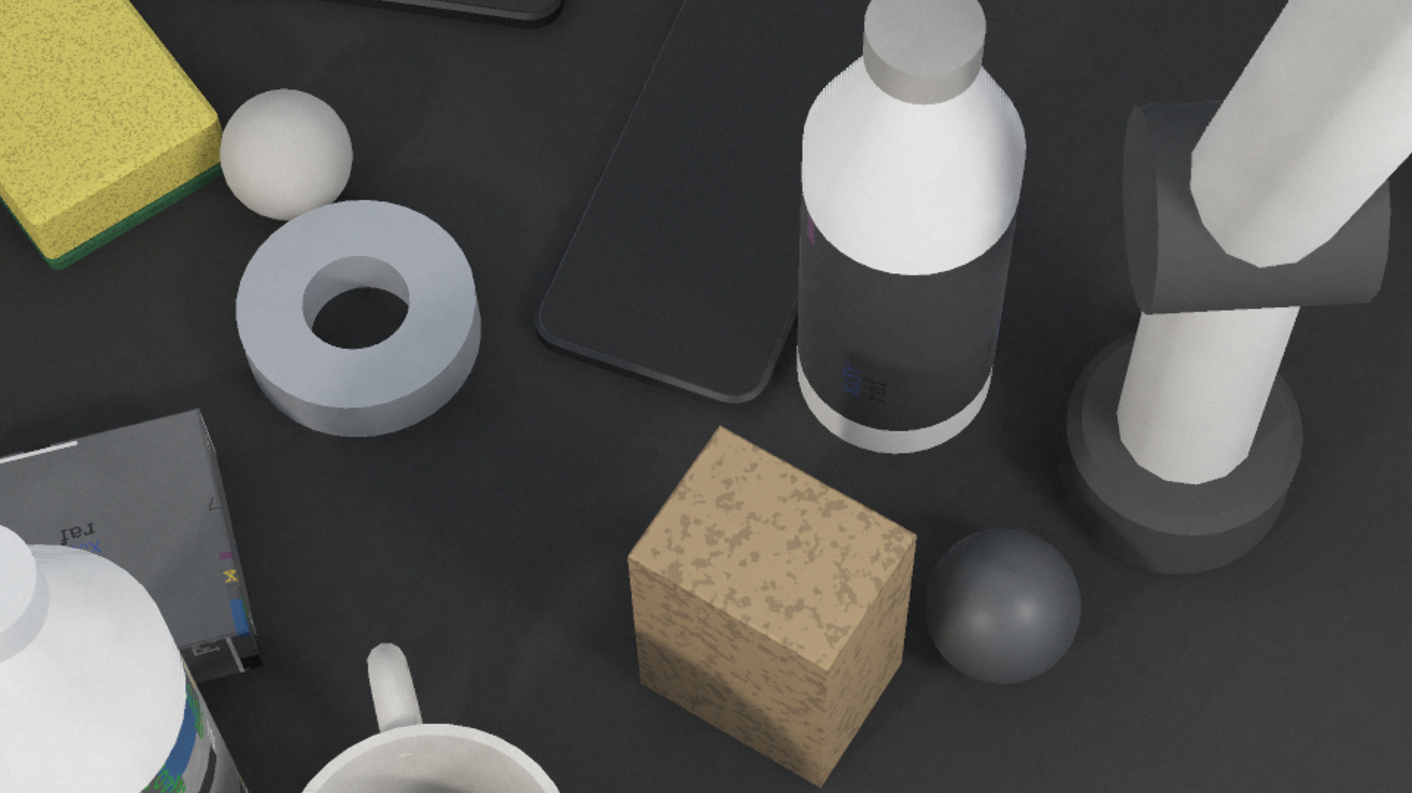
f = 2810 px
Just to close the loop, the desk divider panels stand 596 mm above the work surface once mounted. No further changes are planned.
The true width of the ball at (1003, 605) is 43 mm.
